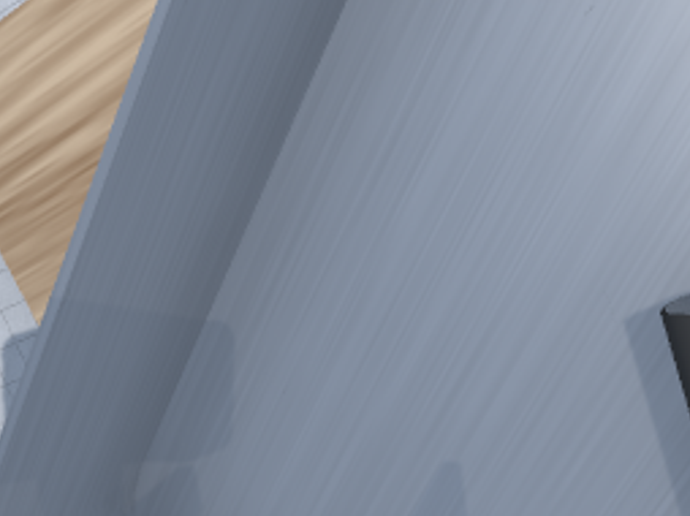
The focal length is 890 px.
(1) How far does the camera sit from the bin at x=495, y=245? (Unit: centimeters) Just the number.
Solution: 20.3
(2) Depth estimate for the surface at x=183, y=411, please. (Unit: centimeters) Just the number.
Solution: 24.6
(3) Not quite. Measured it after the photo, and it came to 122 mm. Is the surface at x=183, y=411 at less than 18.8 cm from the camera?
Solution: Yes.
